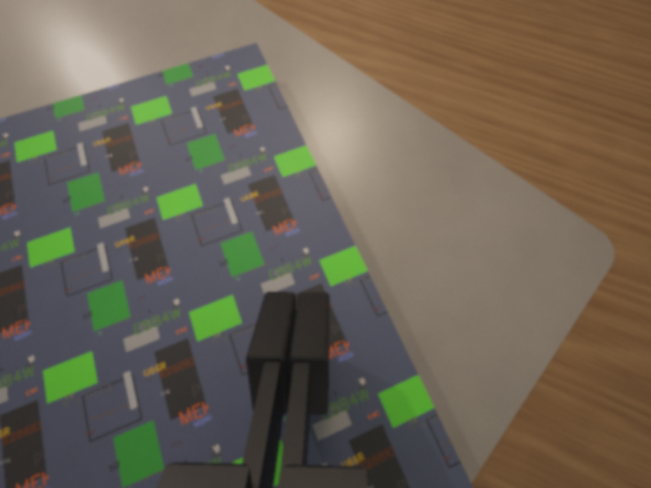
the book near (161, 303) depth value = 12.5 cm.
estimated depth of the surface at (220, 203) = 14 cm.
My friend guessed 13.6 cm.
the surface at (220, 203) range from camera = 14 cm.
